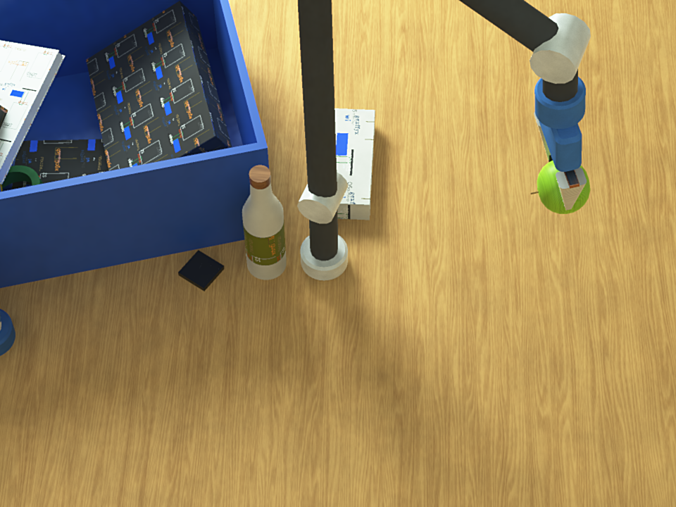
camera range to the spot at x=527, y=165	2.49 meters.
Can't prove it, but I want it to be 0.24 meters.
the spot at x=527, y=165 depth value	2.49 meters.
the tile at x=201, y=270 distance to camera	2.37 meters.
